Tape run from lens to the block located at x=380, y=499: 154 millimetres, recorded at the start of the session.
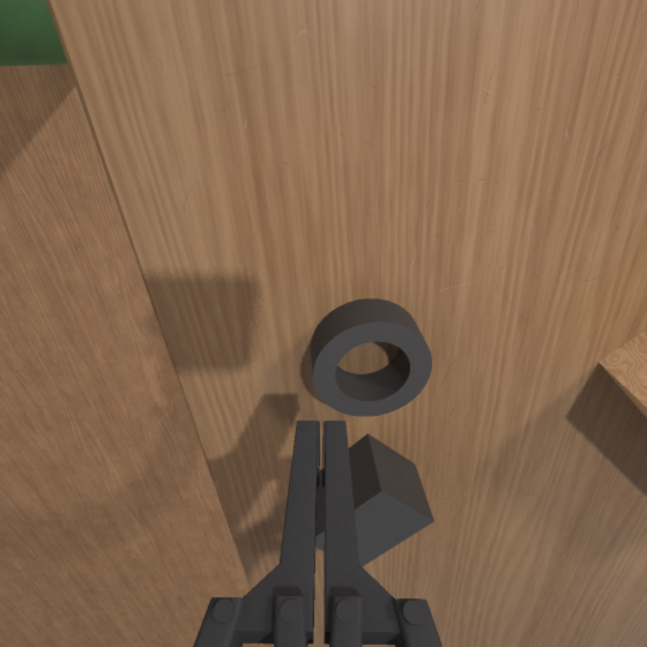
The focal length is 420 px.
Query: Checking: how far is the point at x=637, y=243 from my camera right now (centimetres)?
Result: It's 13.8 centimetres away.
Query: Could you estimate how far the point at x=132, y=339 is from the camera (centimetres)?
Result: 89.6 centimetres.
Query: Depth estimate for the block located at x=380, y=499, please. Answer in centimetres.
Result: According to the information above, 15.4 centimetres.
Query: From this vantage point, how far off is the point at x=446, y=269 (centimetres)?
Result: 13.7 centimetres.
